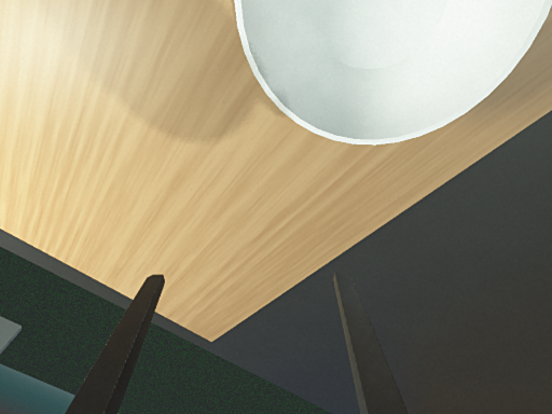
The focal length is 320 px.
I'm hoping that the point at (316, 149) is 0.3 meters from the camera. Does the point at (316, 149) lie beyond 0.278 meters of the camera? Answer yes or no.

no

